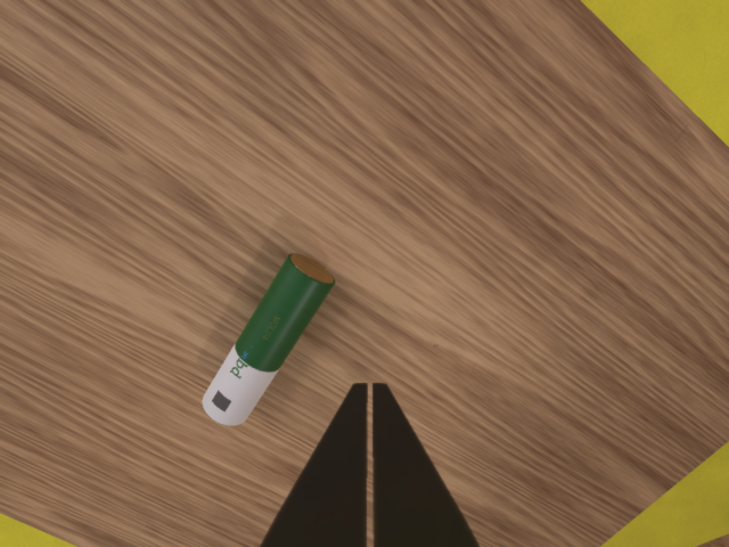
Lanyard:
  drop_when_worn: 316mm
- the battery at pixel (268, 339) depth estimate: 132mm
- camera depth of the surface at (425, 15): 119mm
